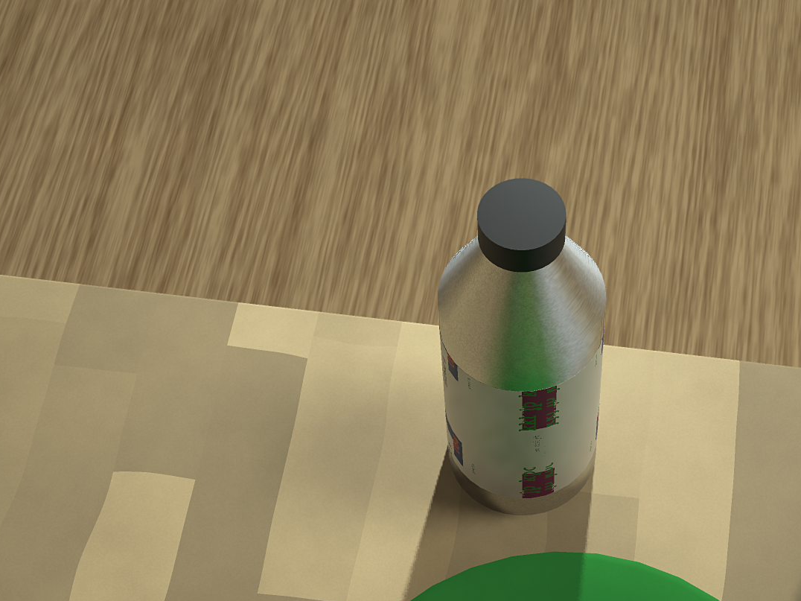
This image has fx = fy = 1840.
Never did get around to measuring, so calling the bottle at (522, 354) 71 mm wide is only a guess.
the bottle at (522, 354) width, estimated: 59 mm
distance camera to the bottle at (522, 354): 642 mm
